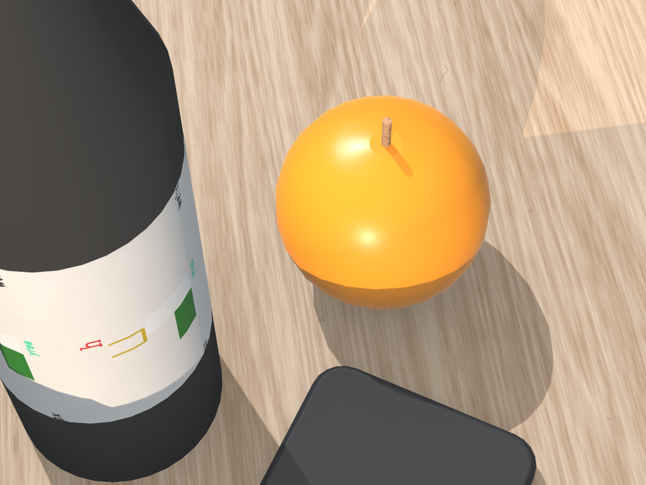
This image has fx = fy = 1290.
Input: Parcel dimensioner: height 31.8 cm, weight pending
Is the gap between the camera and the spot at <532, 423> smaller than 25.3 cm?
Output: No
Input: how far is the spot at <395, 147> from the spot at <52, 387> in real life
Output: Looks like 11.3 cm.
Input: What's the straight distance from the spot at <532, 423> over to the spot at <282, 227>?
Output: Looks like 9.2 cm.
